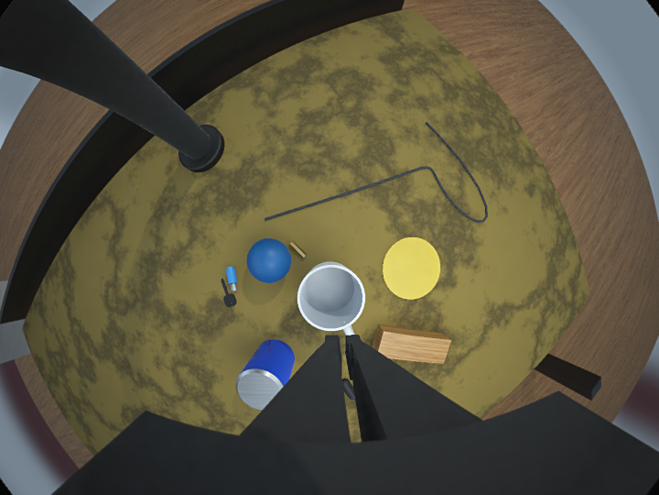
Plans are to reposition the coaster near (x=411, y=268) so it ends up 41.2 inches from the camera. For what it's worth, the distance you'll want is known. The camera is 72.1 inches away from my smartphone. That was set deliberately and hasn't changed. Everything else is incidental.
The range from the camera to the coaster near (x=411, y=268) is 15.6 inches.
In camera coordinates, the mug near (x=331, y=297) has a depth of 15.5 inches.
